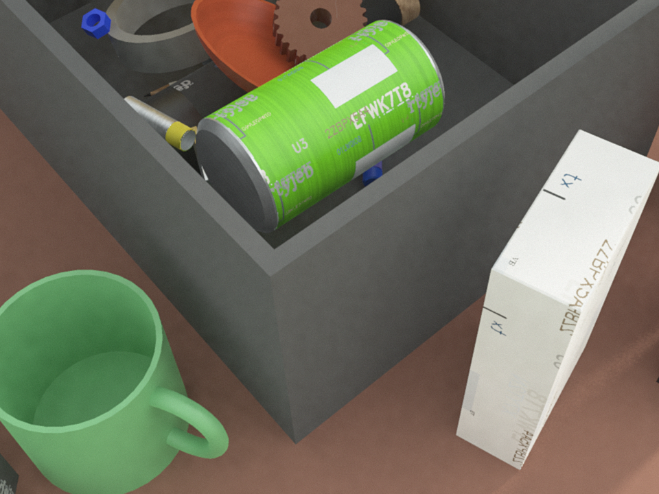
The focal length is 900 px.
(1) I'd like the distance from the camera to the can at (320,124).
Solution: 441 mm
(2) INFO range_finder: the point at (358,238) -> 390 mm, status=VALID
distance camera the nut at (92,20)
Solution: 603 mm
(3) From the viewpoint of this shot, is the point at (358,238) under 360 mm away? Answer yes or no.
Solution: No
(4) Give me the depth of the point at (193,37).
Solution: 582 mm
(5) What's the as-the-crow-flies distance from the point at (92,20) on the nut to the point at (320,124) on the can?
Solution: 241 mm
